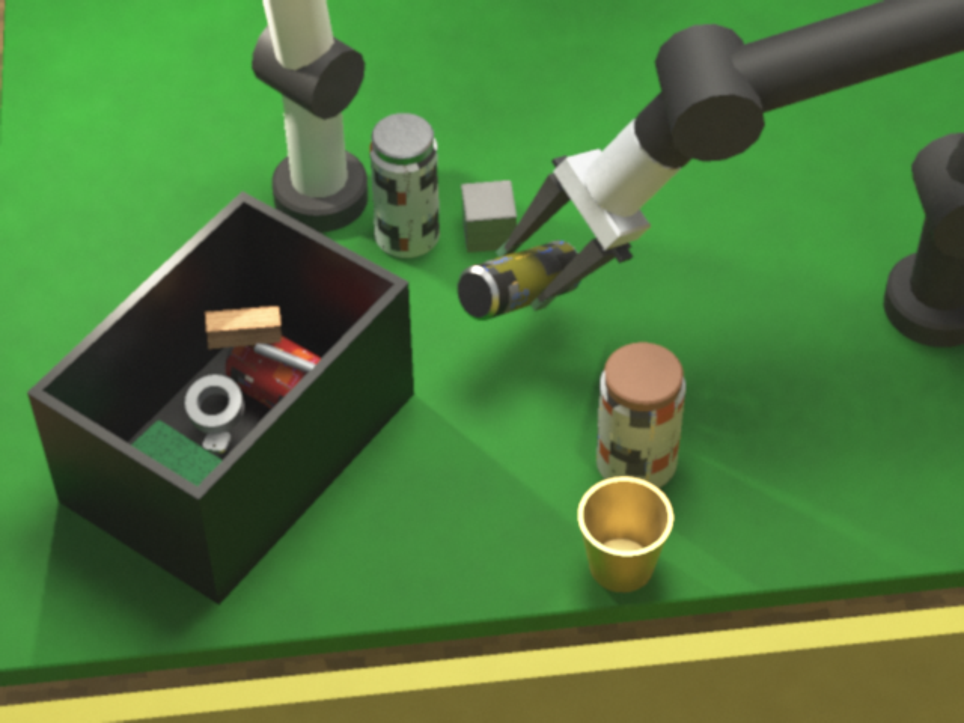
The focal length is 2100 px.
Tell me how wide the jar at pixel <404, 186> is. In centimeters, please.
About 7 cm

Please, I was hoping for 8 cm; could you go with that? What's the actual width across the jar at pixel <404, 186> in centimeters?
About 7 cm

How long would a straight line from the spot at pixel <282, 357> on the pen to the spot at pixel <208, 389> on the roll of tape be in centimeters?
About 8 cm

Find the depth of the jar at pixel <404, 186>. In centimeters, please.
About 210 cm

